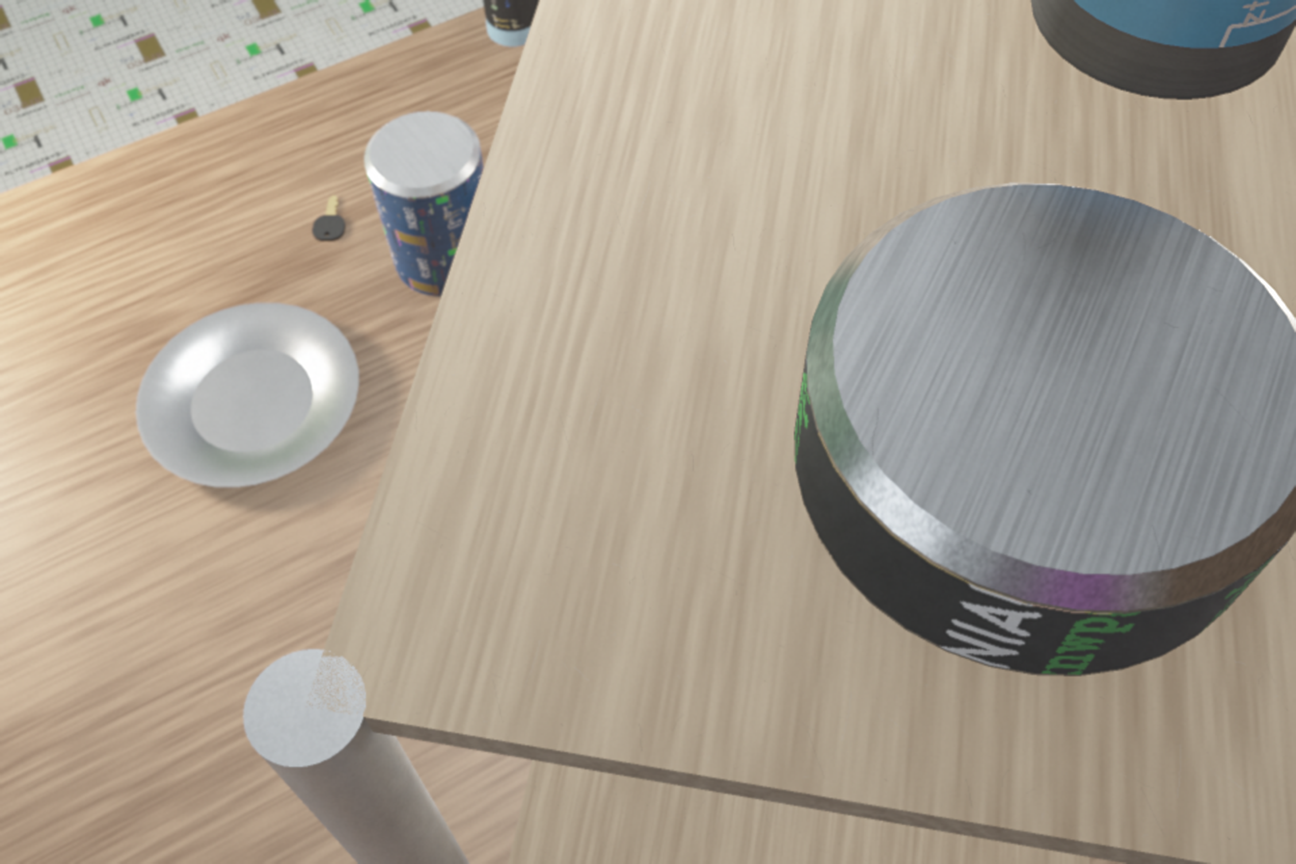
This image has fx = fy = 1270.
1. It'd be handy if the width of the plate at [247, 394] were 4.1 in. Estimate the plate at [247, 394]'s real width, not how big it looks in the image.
5.6 in
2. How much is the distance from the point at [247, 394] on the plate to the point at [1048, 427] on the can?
28.3 in
